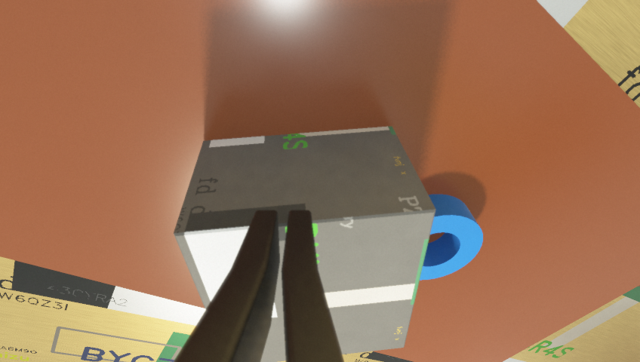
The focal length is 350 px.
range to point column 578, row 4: 155 millimeters.
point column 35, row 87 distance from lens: 154 millimeters.
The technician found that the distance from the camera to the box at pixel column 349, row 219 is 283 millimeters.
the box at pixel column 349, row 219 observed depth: 283 millimeters.
